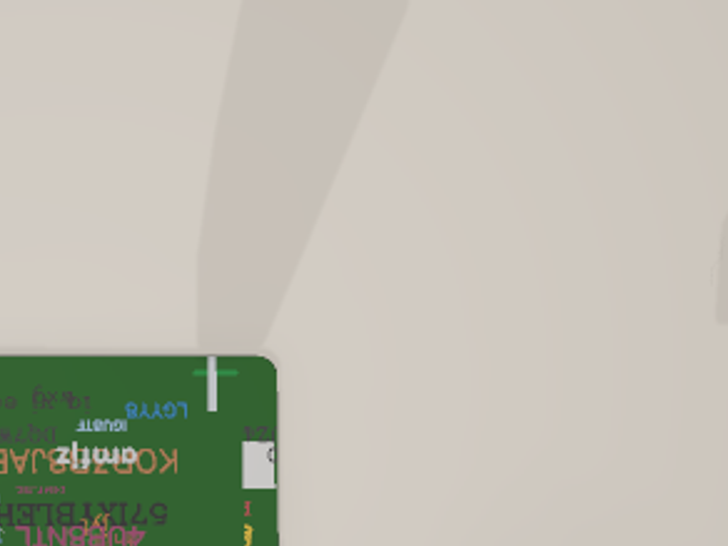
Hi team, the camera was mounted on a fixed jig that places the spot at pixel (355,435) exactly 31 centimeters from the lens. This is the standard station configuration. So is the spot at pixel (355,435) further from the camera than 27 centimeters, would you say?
Yes
